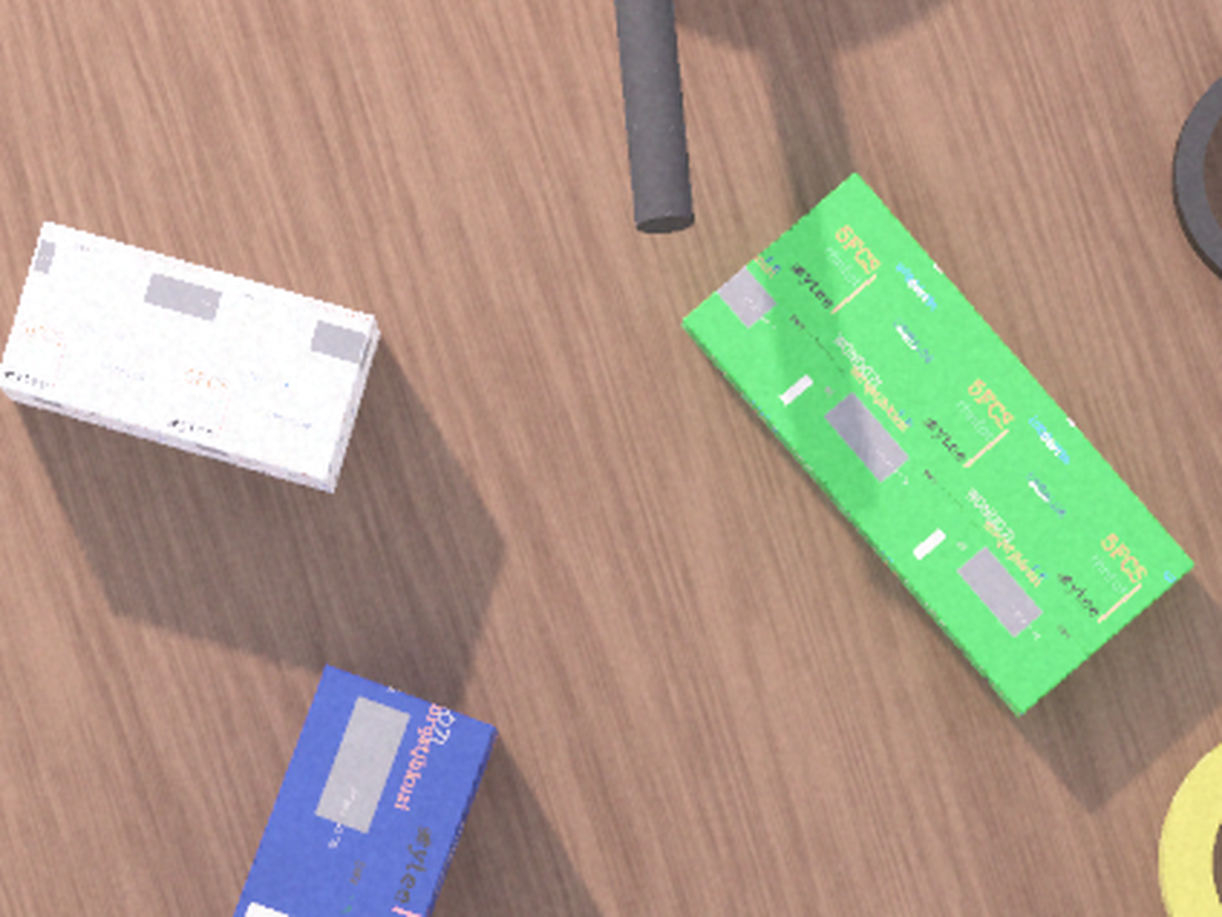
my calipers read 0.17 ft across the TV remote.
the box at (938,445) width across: 0.3 ft
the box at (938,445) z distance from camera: 8.9 ft
